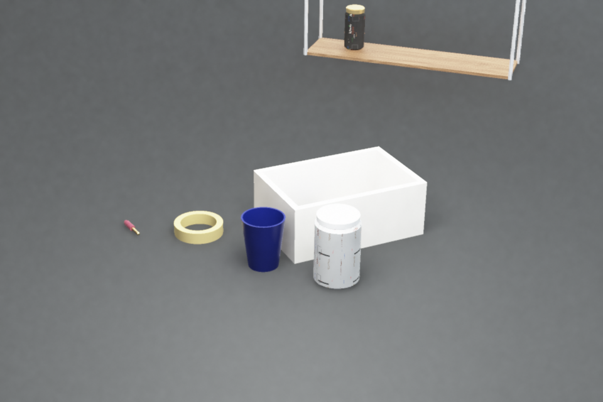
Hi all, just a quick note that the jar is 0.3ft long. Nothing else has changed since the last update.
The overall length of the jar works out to 0.3ft.
